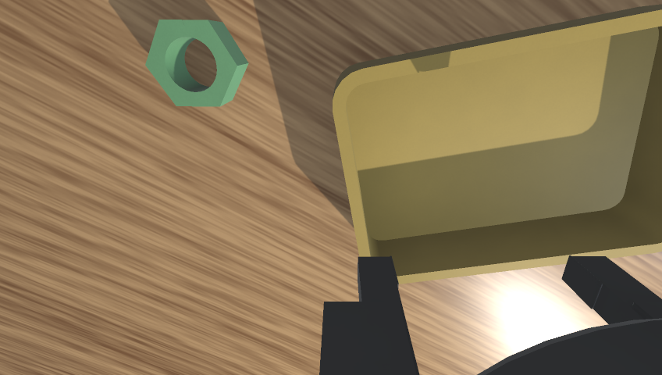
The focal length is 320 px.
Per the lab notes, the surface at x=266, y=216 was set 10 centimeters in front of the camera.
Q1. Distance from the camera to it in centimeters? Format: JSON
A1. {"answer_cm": 10}

